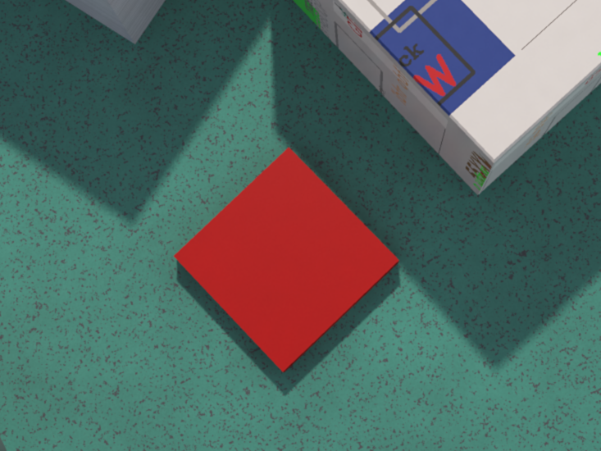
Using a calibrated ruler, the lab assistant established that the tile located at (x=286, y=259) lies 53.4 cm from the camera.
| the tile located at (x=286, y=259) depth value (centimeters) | 53.4 |
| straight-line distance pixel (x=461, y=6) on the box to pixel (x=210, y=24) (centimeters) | 12.3 |
